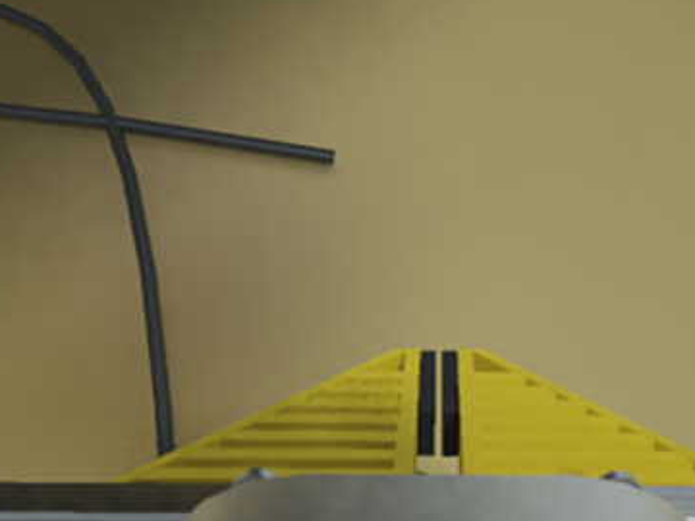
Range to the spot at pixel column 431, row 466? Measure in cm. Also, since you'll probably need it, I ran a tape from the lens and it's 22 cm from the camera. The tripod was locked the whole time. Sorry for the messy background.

22 cm

